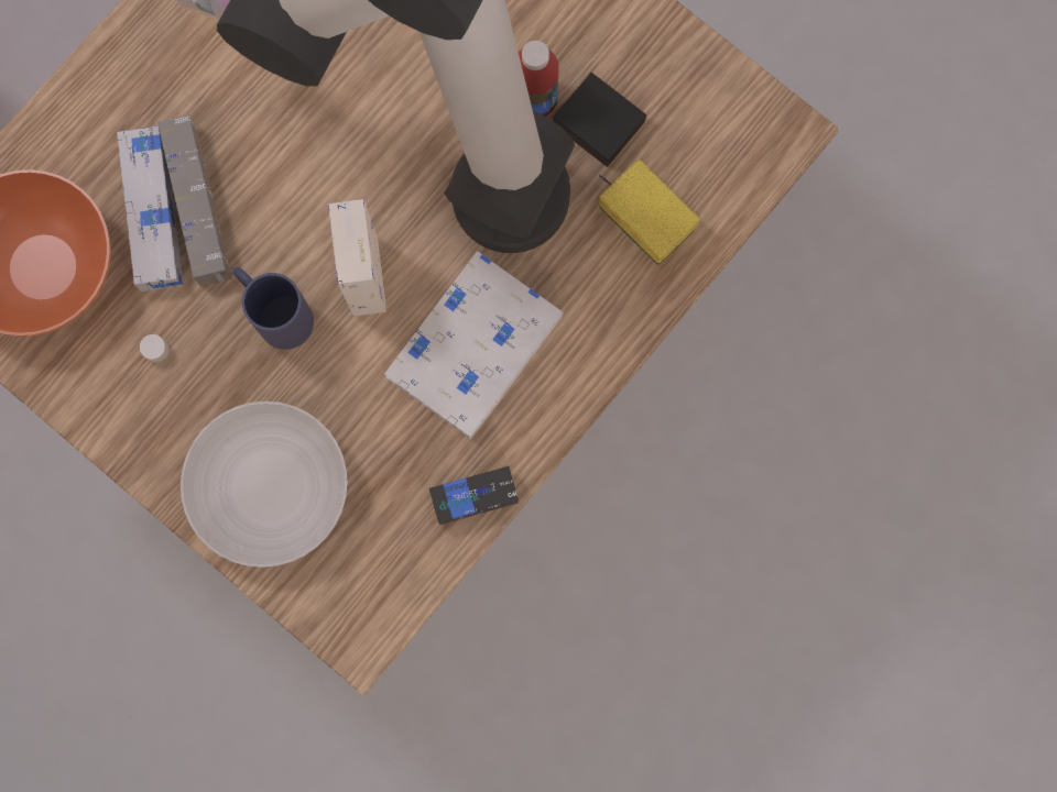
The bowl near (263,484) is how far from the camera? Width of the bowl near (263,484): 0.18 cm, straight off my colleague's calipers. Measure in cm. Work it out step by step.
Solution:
0.18 cm can't be right, so I'll go by the picture.
Physical span ≈ 18.5 cm
Opposite edges: (181, 484), (346, 484)
Span in pixels = 346 − 181 = 165 px
Focal length ≈ 1700 px
Depth = focal length × physical span ÷ span in pixels = 1700 × 18.5 ÷ 165 = 190.6 cm
